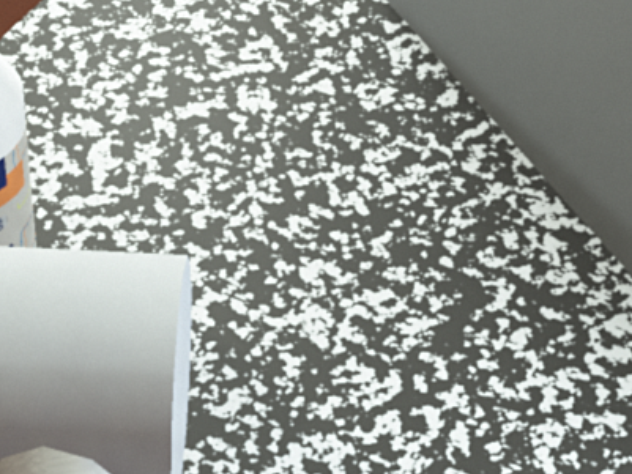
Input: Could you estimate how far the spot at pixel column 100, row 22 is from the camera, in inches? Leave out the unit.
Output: 43.9
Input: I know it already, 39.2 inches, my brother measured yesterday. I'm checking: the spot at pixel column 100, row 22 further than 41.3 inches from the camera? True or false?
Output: False.
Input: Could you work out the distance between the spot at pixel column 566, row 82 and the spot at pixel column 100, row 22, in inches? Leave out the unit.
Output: 9.5
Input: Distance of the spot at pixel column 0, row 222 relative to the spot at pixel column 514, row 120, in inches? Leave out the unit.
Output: 9.8
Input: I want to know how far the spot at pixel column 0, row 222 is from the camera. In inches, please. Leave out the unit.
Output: 32
